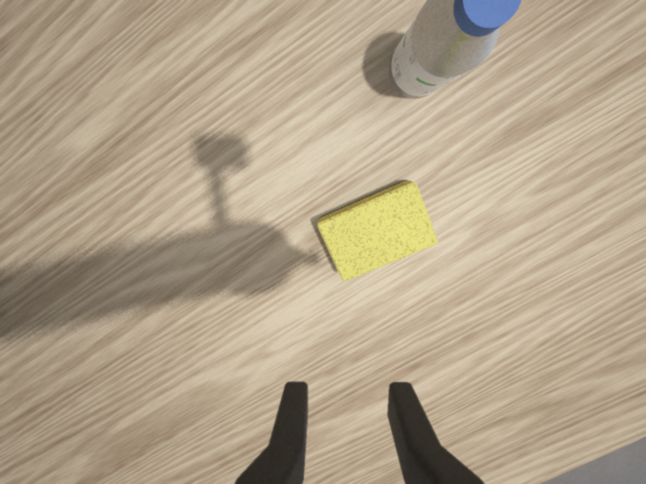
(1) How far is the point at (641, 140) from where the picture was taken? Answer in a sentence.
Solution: The camera sees the point at (641, 140) at a depth of 32.1 cm.
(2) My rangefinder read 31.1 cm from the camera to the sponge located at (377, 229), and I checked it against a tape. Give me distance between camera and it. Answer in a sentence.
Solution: The distance from the camera to the sponge located at (377, 229) is 31.1 cm.
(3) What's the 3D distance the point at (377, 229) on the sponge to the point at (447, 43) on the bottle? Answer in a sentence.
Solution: From the point at (377, 229) on the sponge to the point at (447, 43) on the bottle it is 15.8 cm.
